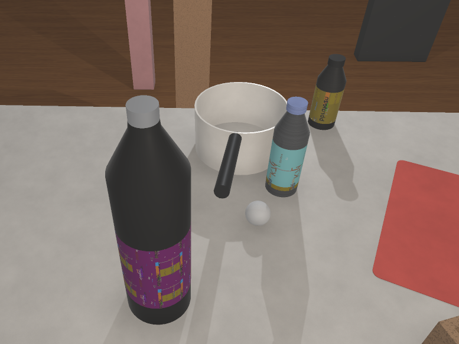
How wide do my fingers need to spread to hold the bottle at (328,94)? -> approximately 5.2 cm
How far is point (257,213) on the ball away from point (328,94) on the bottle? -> approximately 31.4 cm
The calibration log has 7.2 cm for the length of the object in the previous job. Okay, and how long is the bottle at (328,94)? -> approximately 14.9 cm
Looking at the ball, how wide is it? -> approximately 3.8 cm
